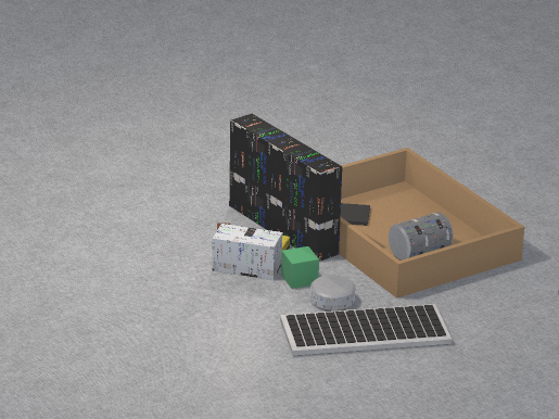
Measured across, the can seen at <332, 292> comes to 0.08 m.
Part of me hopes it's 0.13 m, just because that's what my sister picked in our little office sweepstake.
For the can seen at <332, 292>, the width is 0.08 m.
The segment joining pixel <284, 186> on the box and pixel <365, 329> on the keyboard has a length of 0.41 m.
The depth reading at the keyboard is 4.48 m.
